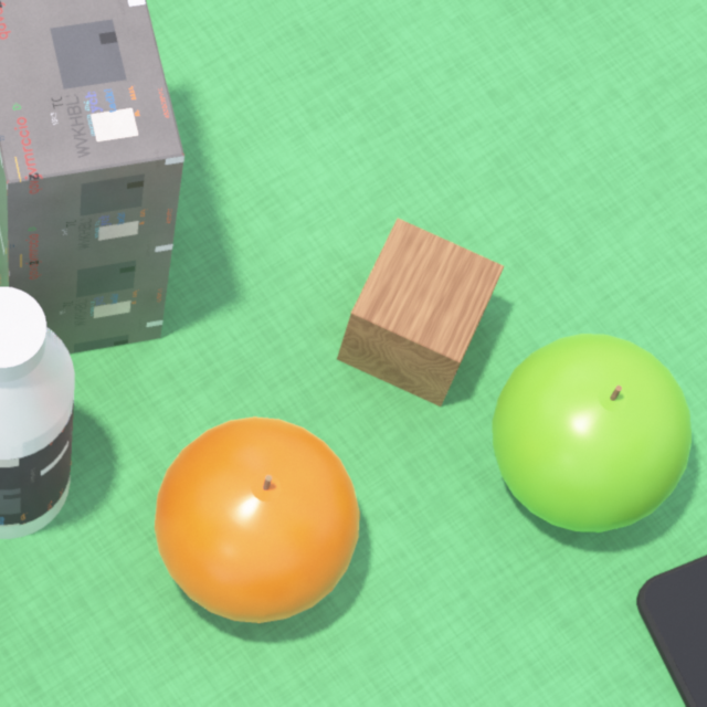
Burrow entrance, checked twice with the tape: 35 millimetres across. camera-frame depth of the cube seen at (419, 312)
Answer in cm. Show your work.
True size ≈ 4.7 cm
Edge pixels: (364, 287), (471, 336)
Size in pixels = sqrt((471 - 364)^2 + (336 - 287)^2) = 118 px
Focal length ≈ 2270 px
Distance from the camera = focal length * true size / size in pixels = 2270 * 4.7 / 118 = 90.4 cm
